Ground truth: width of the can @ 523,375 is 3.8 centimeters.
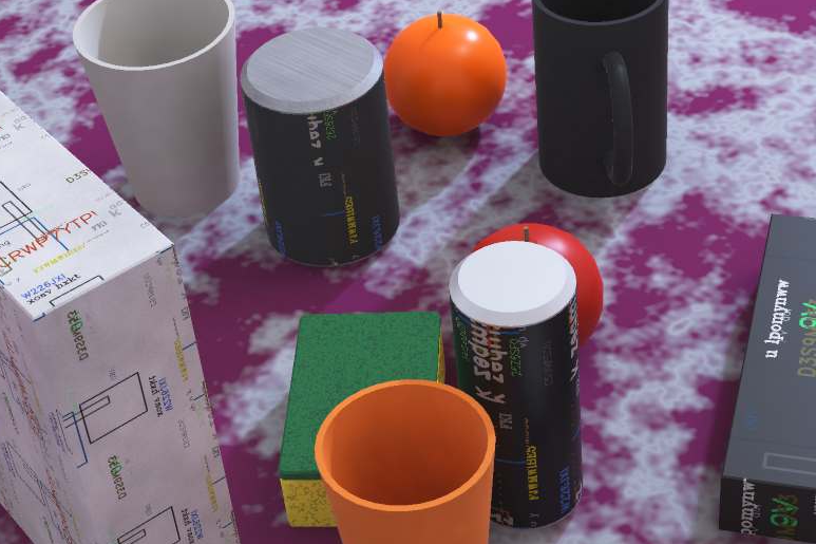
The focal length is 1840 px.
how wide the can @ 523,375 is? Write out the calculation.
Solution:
Actual span ~ 3.8 cm (your figure)
No estimate is needed, so the answer is 3.8 cm.
